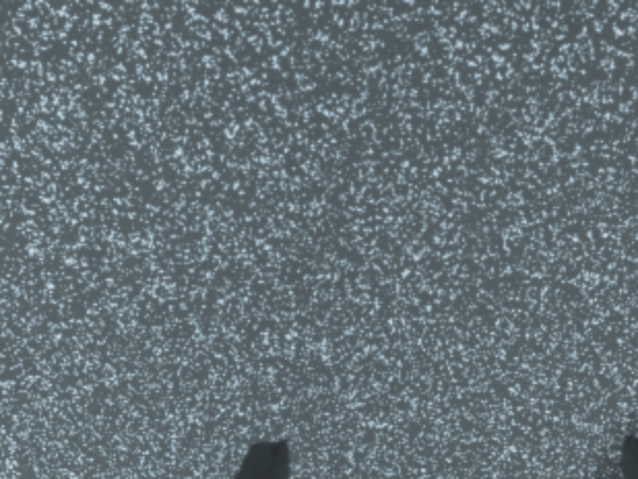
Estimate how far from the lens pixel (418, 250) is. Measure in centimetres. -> 23.5 centimetres
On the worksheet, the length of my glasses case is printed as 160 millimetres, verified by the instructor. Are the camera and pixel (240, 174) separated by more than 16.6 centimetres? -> Yep
